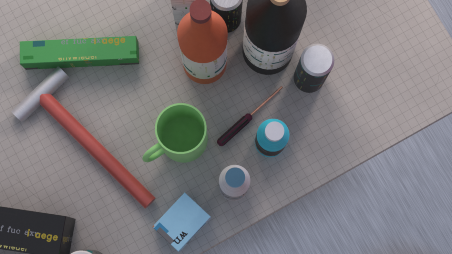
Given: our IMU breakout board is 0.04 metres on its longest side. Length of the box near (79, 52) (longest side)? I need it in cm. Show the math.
Distance ≈ 135.8 cm
Endpoints: (19, 55), (138, 49)
Size in the image = √((138 − 19)² + (55 − 49)²) = 119 px
Focal length ≈ 810 px
True size = distance × size in the image ÷ focal length = 135.8 × 119 ÷ 810 = 20.0 cm
